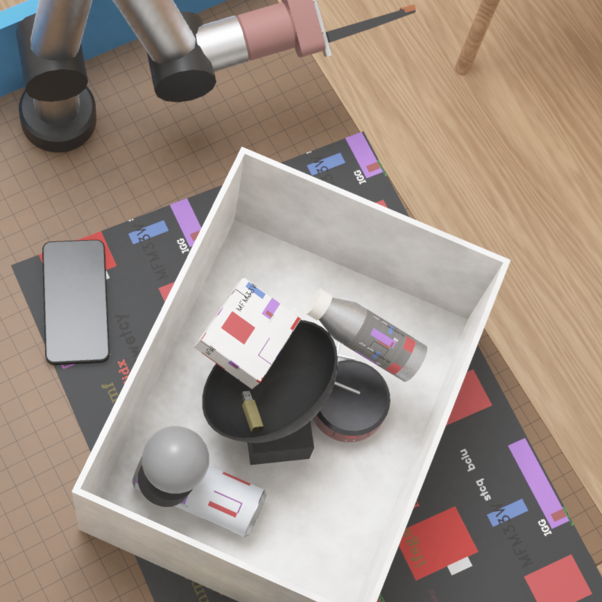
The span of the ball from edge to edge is 0.06m.
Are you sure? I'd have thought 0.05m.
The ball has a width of 0.06m.
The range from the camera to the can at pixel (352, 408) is 1.51m.
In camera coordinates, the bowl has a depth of 1.47m.
